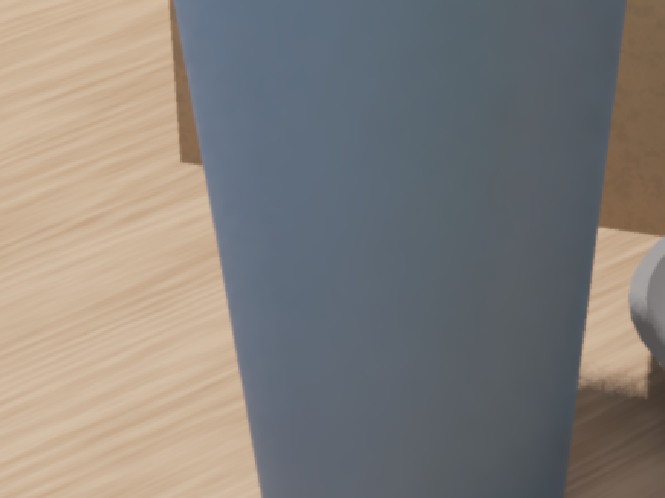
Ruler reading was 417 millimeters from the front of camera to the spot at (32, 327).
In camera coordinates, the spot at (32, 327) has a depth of 417 millimeters.
